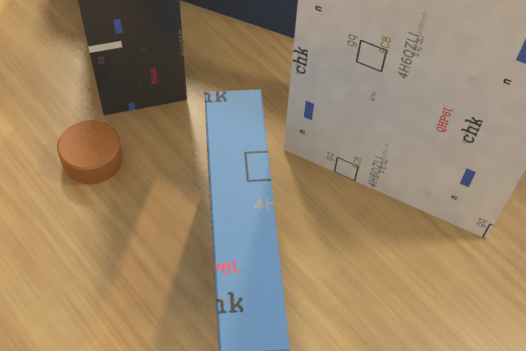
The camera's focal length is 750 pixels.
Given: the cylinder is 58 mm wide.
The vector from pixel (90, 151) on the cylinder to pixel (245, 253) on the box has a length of 235 mm.
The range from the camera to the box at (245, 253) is 550 mm.
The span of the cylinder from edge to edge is 58 mm.
